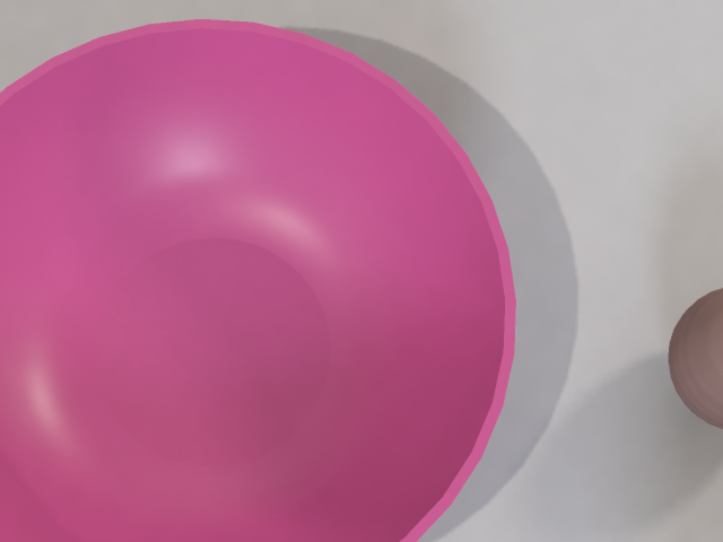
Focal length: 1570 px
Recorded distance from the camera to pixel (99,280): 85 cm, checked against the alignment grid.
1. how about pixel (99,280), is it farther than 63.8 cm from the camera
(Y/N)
Y
